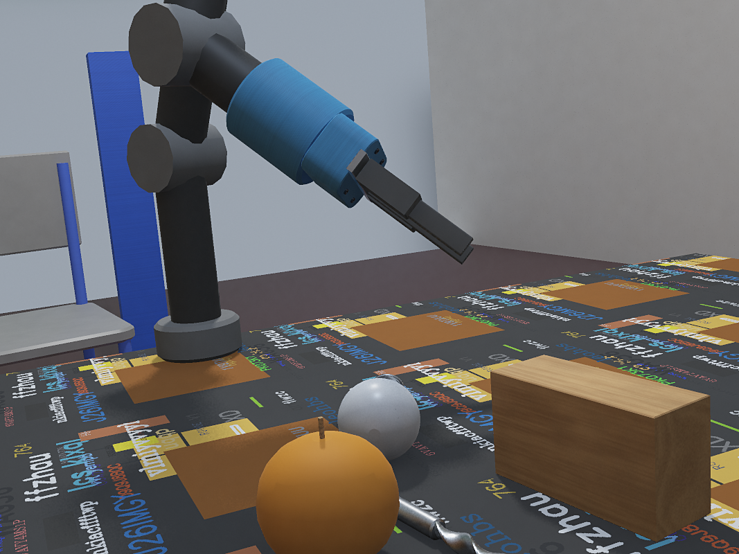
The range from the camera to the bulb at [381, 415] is 50.2 cm.
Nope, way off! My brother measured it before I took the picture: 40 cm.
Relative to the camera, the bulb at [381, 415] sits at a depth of 40 cm.
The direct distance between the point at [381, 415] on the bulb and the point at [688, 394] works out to 13.9 cm.
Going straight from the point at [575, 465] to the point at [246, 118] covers 28.6 cm.
